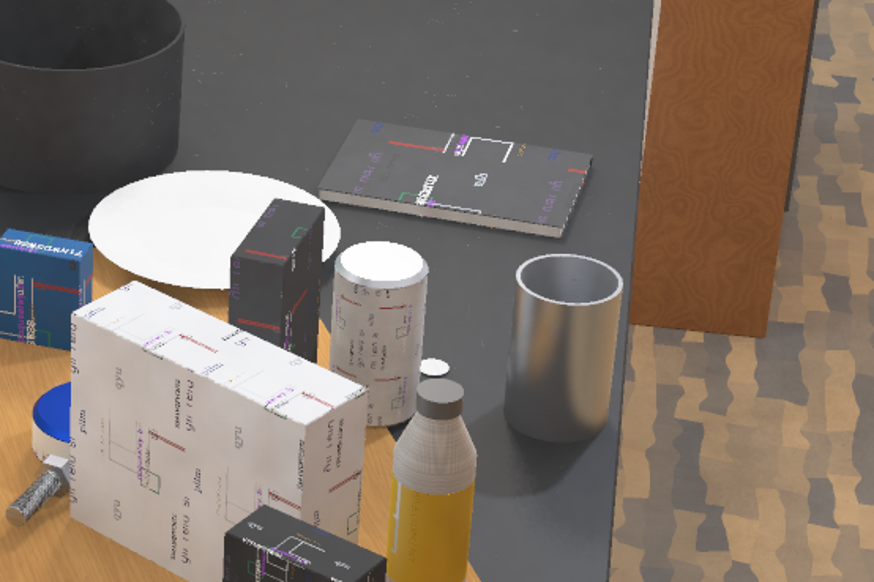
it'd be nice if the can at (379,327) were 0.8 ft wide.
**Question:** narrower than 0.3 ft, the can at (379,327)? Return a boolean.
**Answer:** True

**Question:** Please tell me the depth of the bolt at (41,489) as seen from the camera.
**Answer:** 6.3 ft.

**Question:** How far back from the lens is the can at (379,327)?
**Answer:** 6.5 ft.

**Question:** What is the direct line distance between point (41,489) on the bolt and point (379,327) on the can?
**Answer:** 0.9 ft.

